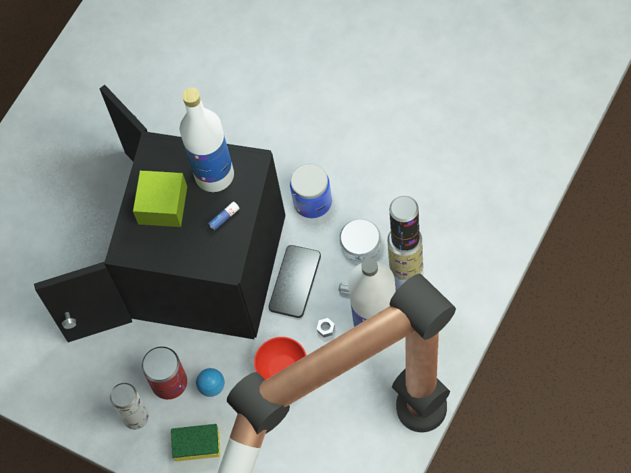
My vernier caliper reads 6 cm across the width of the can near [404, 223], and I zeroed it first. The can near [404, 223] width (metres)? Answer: 0.06
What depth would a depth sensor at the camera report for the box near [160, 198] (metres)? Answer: 3.31
